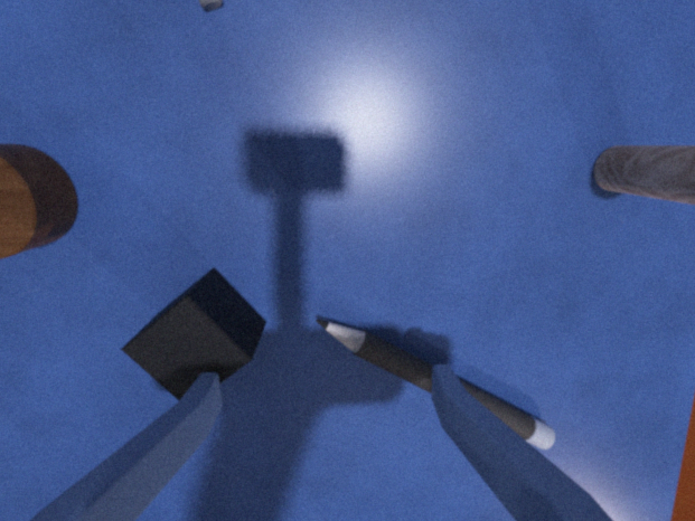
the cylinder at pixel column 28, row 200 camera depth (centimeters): 15.2
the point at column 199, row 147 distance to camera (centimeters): 17.5
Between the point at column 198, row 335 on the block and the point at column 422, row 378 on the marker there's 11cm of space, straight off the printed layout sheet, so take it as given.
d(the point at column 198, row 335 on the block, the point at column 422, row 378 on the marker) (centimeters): 11
